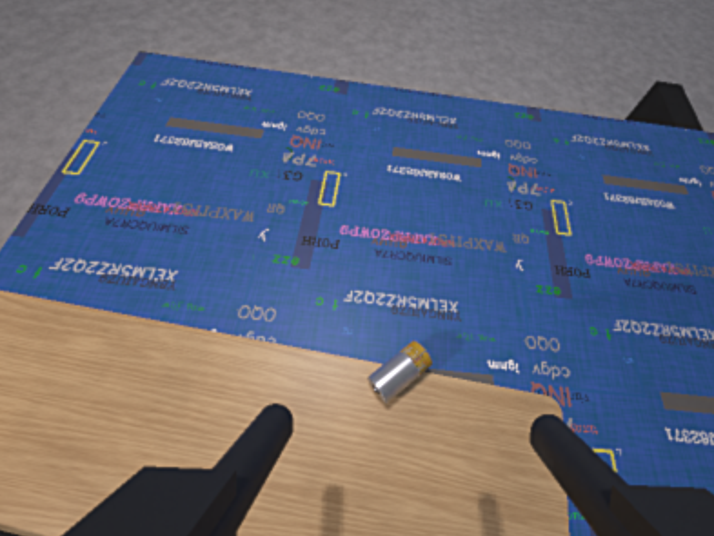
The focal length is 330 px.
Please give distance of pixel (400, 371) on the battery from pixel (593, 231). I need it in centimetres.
28.5 cm

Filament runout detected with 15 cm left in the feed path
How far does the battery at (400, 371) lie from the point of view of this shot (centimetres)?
25.1 cm

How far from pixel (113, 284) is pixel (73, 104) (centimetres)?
175.3 cm

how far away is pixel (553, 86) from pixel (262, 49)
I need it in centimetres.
154.7 cm

